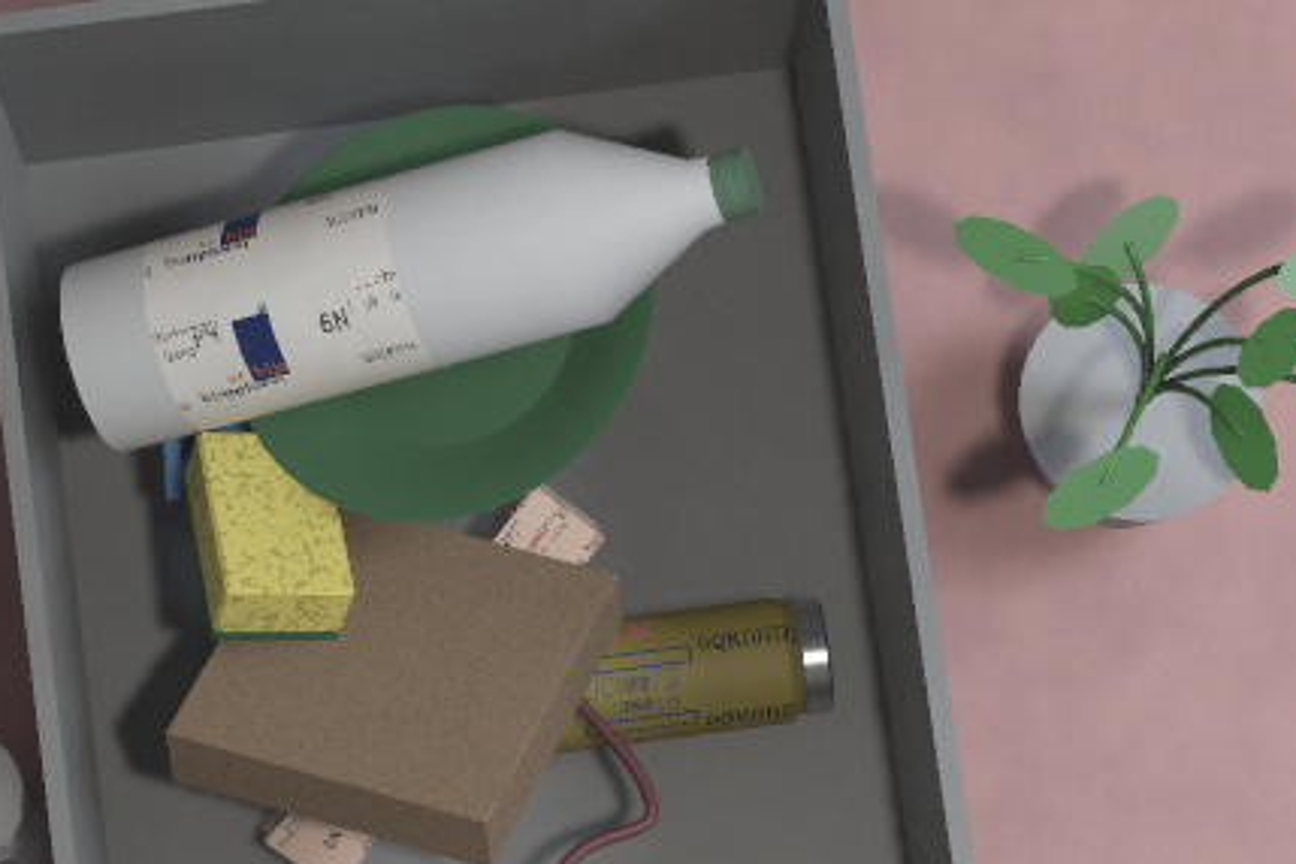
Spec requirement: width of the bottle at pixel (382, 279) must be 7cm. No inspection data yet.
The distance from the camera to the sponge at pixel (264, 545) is 236cm.
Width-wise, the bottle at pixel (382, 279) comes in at 9cm.
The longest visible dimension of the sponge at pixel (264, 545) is 10cm.
